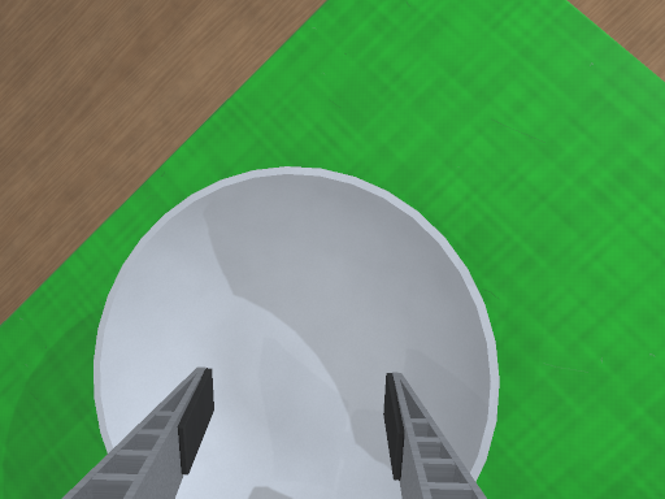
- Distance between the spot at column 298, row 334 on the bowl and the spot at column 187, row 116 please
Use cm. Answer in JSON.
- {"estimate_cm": 102}
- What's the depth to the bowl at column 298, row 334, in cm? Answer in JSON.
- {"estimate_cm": 20.9}
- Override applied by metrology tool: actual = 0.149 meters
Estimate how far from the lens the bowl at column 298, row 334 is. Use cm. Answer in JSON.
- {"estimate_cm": 14.9}
